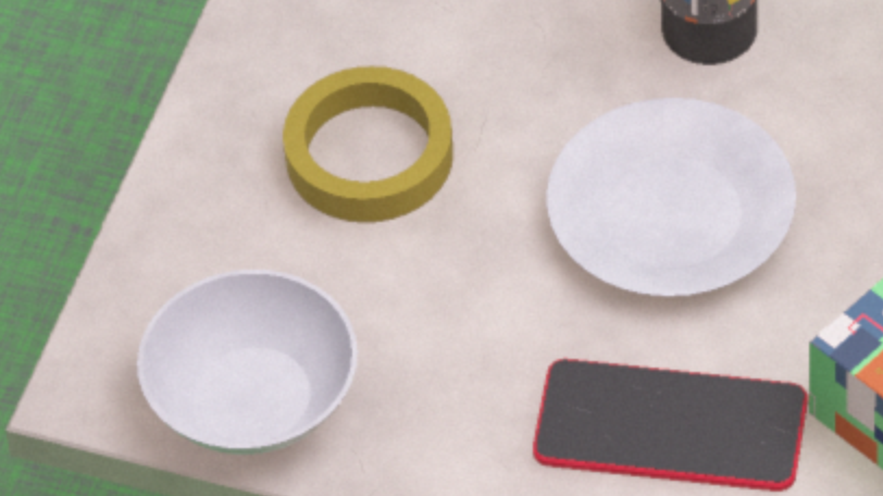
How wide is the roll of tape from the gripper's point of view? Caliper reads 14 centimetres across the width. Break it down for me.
Real size = 14.0 cm (from the question)
No estimate is needed, so the answer is 14.0 cm.
